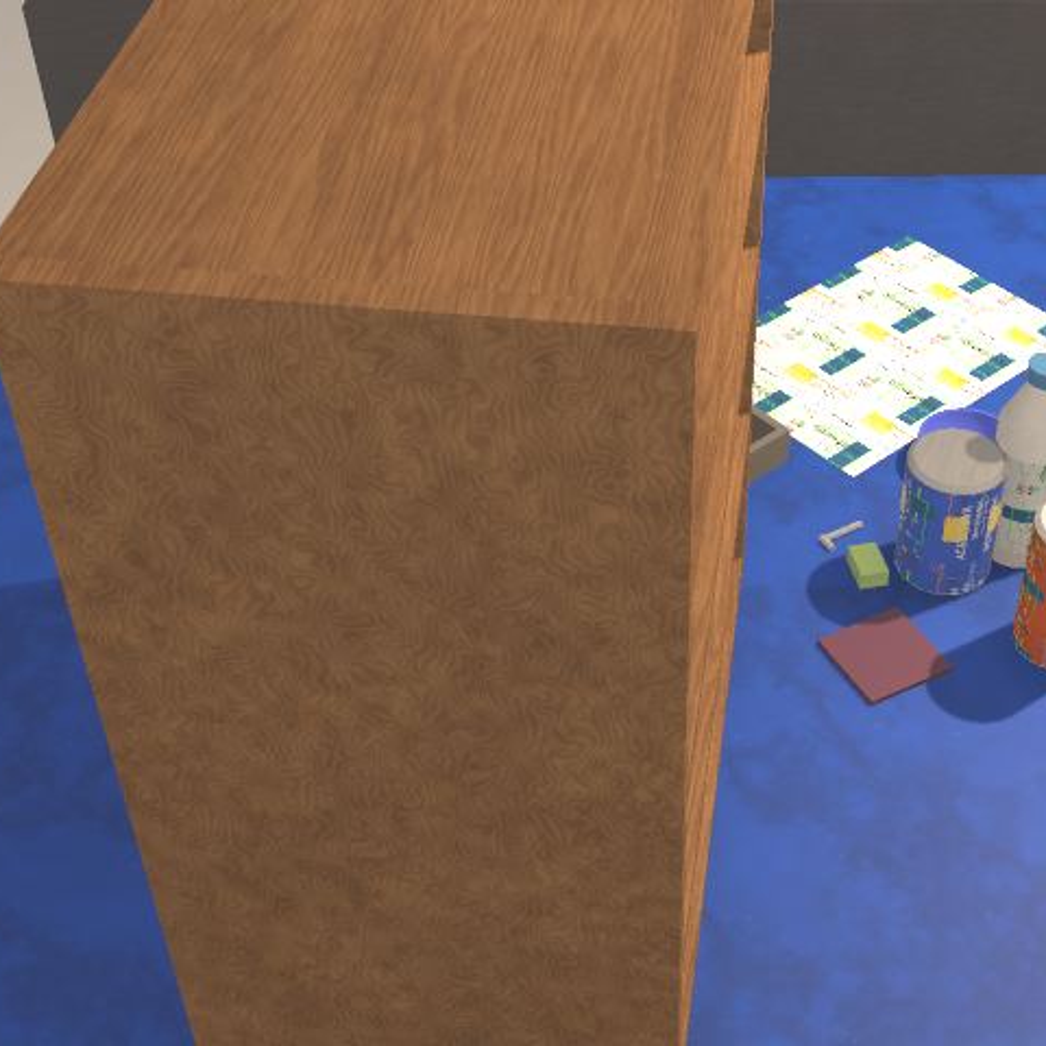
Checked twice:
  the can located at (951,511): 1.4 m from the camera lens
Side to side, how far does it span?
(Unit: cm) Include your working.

Depth = 140.0 cm, as given
Edges: (900, 504), (997, 518)
Apparent size = sqrt((997 - 900)^2 + (518 - 504)^2) = 98 px
Focal length: about 1850 px
Physical size = depth * apparent size / focal length = 140.0 * 98 / 1850 = 7.4 cm
